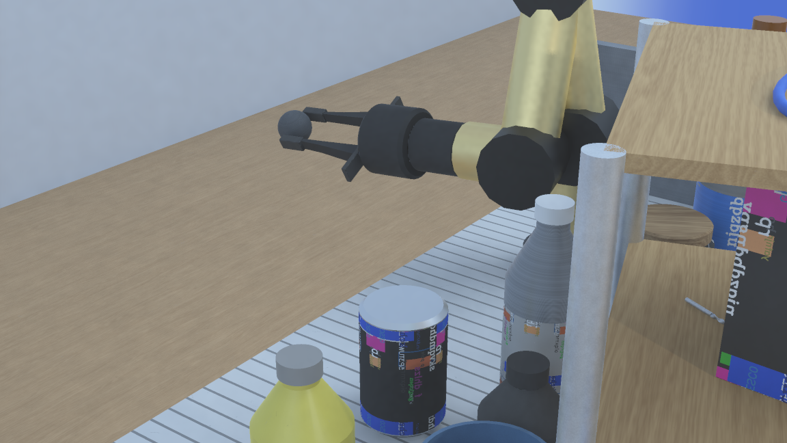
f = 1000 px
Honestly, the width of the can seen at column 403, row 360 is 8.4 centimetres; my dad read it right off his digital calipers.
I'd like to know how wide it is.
8.4 centimetres
